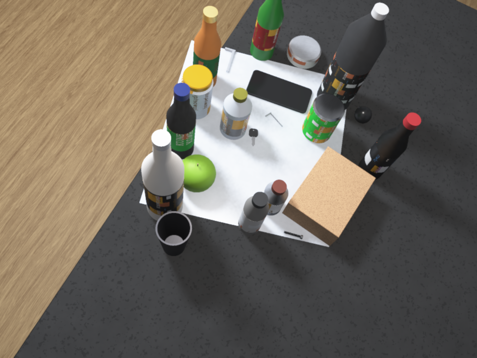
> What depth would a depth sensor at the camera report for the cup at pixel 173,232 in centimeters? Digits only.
97.8
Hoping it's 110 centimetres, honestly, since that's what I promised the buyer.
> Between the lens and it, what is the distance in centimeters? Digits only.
97.8
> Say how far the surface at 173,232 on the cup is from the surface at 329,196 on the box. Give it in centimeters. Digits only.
33.7
